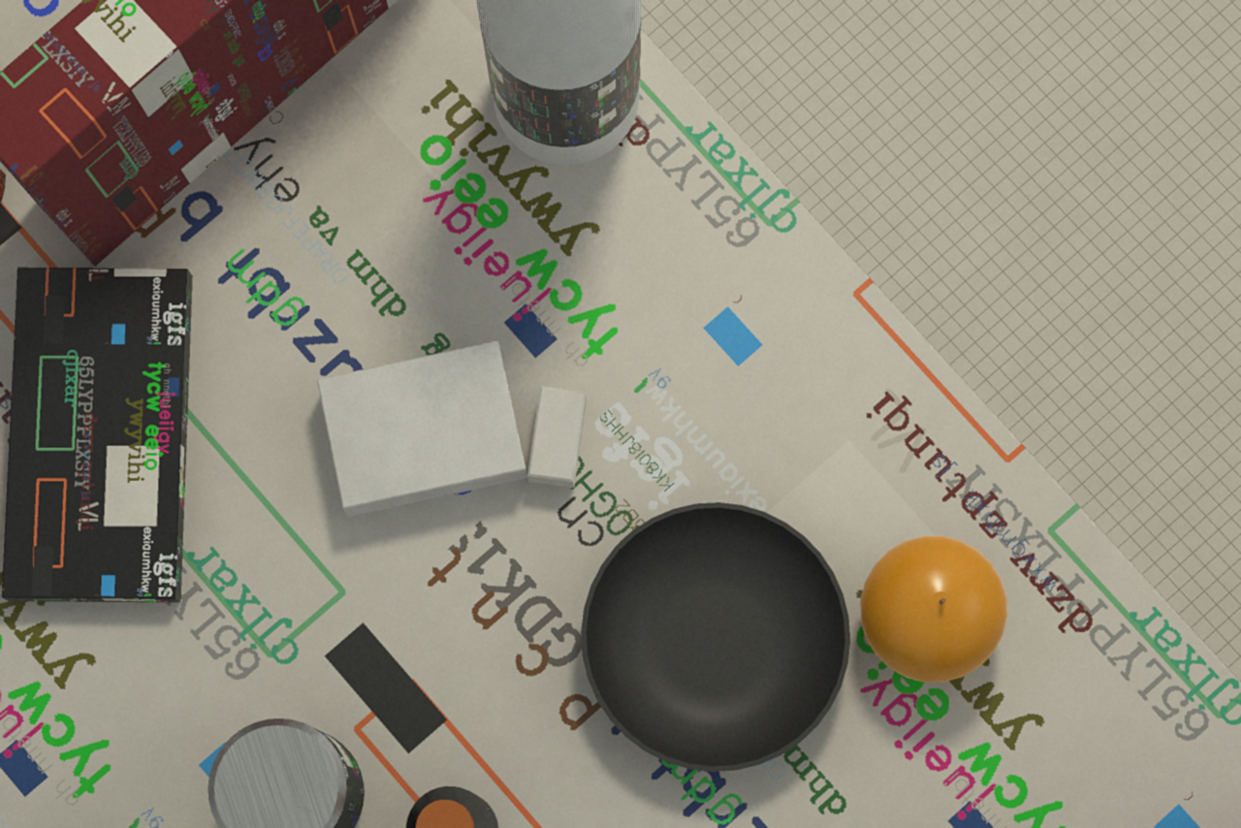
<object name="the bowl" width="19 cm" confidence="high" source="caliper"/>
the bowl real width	19 cm
